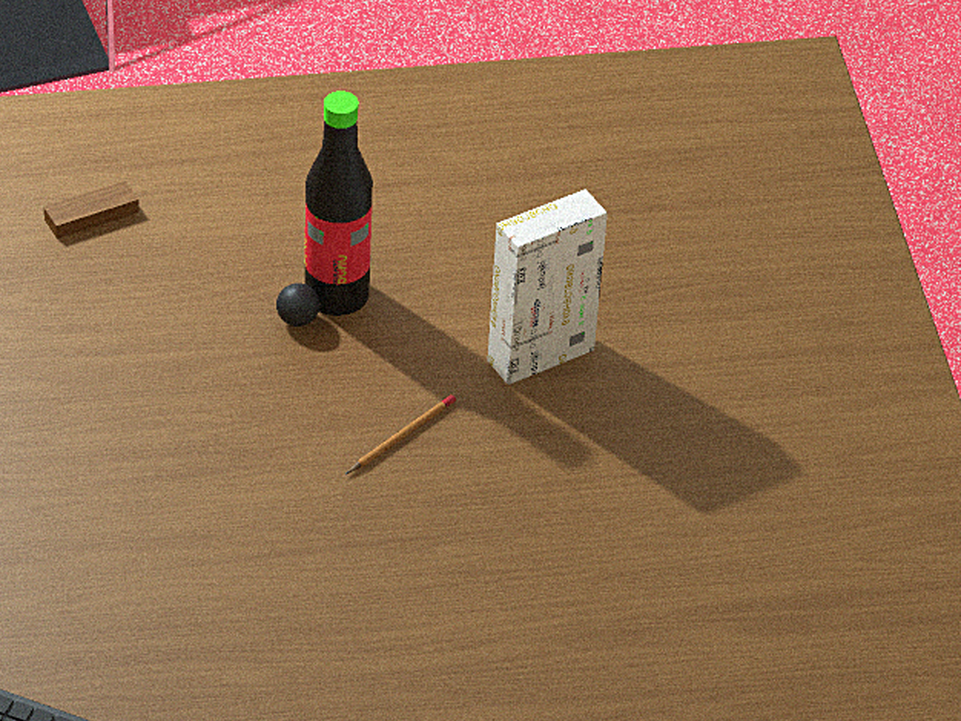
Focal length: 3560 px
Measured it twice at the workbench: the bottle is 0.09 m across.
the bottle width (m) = 0.09
